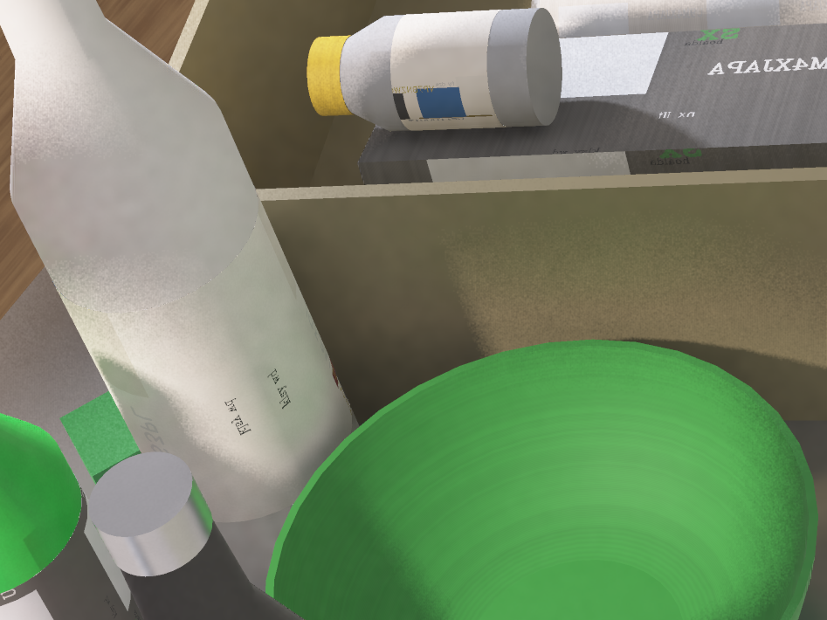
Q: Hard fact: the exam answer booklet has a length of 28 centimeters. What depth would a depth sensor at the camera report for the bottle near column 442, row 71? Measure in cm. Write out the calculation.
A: Real size ~ 9.5 cm
Opposite edges: (307, 77), (562, 65)
Size in pixels = sqrt((562 - 307)**2 + (77 - 65)**2) = 255 px
Focal length ~ 2930 px
Depth = focal length * real size / size in pixels = 2930 * 9.5 / 255 = 109.2 cm
